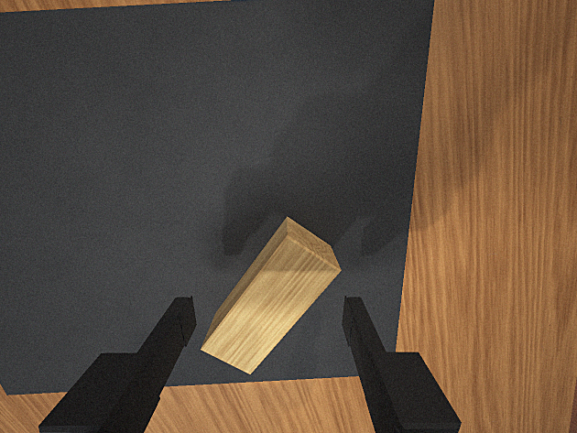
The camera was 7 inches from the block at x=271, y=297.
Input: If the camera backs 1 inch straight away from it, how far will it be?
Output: 8 inches
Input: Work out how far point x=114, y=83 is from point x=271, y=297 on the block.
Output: 7.9 inches
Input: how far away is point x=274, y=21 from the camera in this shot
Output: 6.5 inches
